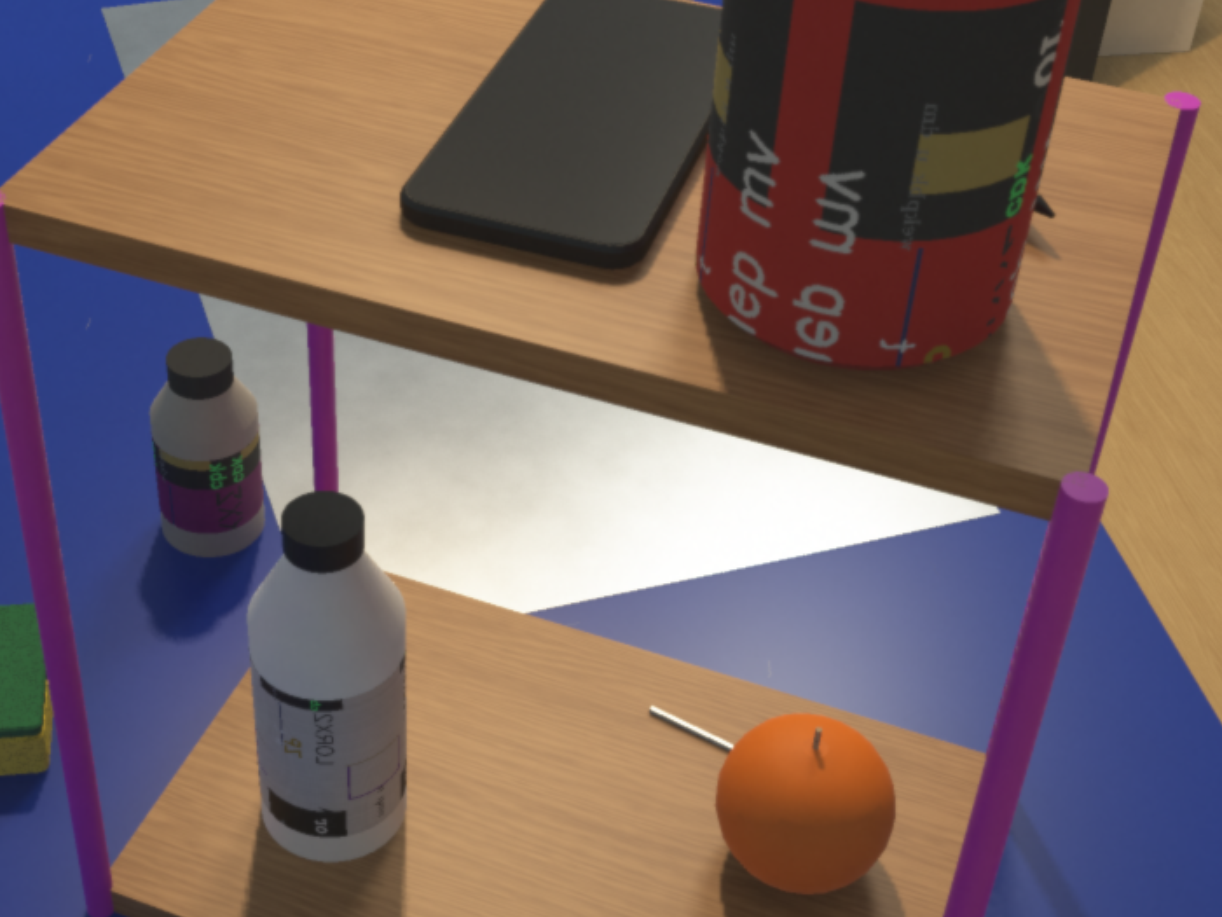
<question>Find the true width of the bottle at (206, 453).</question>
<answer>1.9 inches</answer>
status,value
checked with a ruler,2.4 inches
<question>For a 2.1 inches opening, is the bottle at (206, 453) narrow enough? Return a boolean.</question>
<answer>false</answer>
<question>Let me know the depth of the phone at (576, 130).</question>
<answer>29.3 inches</answer>
